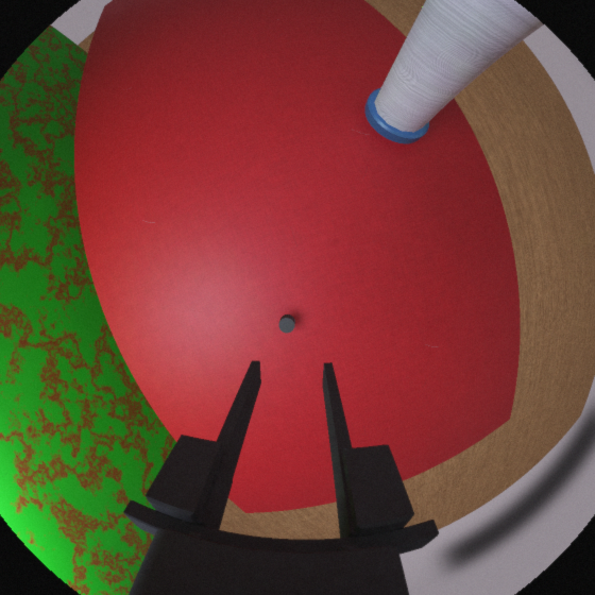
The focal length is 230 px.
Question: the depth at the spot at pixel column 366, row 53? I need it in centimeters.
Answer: Roughly 20.1 cm.

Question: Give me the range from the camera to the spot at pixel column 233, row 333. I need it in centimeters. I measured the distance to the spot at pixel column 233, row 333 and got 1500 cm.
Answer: 1500 cm can't be right. It looks like about 28.2 cm.

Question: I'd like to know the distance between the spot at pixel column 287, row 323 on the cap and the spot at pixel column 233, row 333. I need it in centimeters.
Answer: Just about 7.5 cm.

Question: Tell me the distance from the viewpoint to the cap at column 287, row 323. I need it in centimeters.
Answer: About 26.2 cm from the camera.

